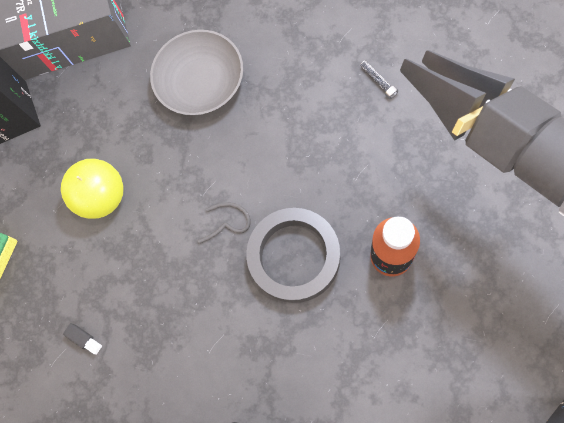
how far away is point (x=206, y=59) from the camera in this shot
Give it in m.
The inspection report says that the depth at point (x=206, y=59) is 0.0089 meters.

It looks closer to 0.81 meters, so I'd double-check that 0.0089 meters.

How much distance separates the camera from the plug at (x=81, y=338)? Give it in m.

0.72 meters.

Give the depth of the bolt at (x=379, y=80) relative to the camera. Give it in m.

0.77 meters.

